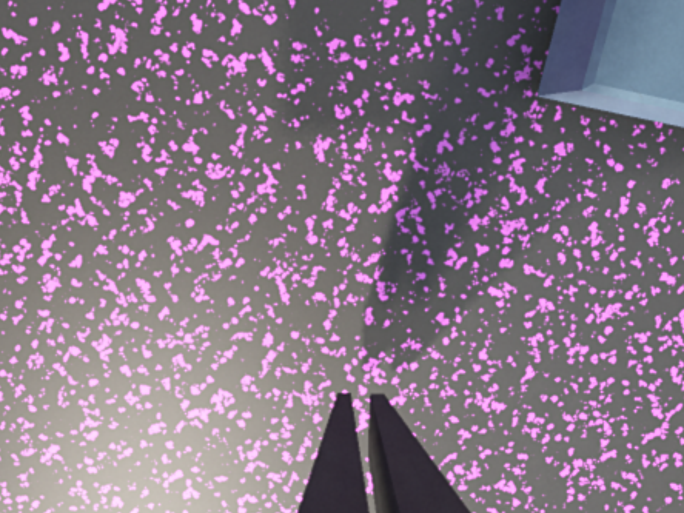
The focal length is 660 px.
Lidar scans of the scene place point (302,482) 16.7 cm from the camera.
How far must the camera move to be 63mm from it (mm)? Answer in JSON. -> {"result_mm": 104}
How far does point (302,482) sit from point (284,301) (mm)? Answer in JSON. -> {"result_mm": 49}
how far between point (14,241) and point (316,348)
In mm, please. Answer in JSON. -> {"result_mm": 75}
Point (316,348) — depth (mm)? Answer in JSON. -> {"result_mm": 160}
